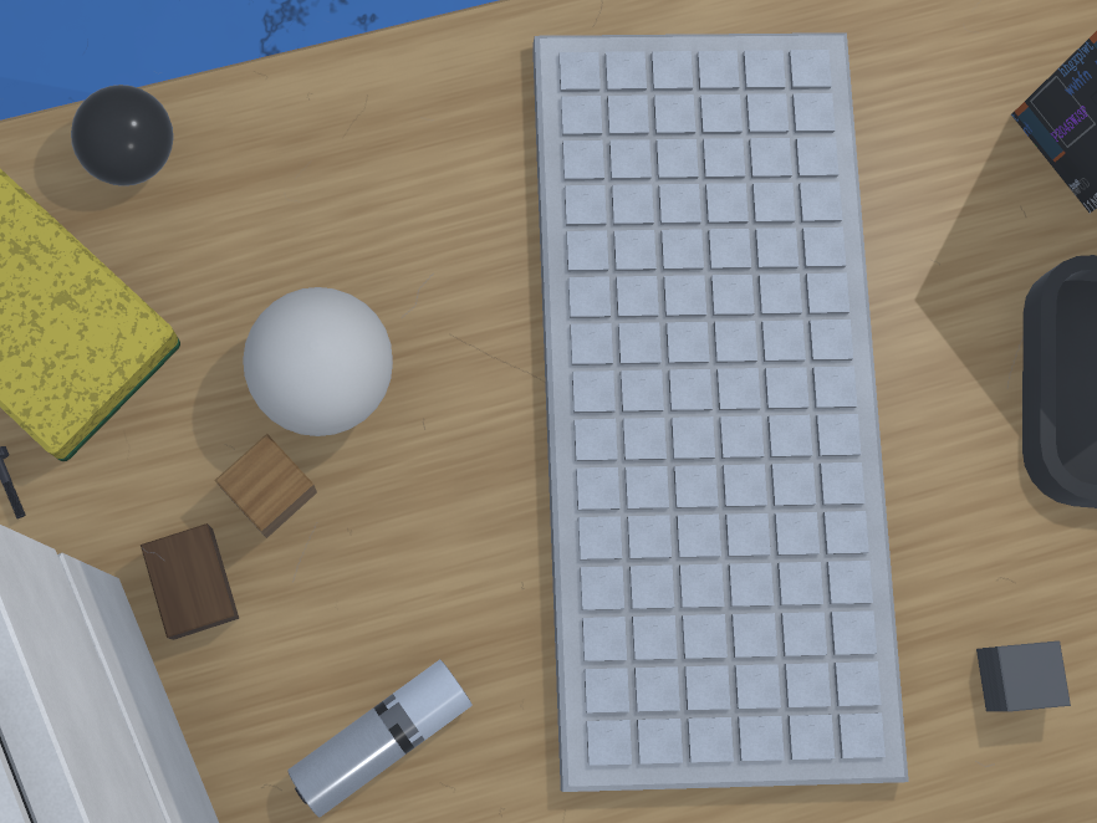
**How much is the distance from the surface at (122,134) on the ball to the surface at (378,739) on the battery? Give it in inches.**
9.8 in

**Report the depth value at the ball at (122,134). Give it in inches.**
24.6 in

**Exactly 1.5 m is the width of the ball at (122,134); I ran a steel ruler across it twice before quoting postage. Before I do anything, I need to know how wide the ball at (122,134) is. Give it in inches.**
1.5 m can't be right. It looks like about 1.5 in.

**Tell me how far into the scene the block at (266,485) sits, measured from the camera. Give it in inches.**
24 in

